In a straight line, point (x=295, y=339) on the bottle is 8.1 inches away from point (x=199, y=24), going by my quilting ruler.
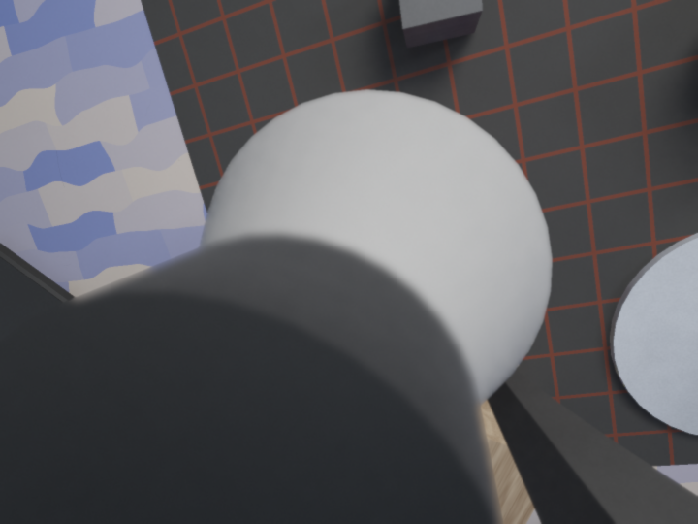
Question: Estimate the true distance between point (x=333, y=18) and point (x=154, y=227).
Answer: 5.2 inches

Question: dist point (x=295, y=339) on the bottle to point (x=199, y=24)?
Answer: 8.1 inches

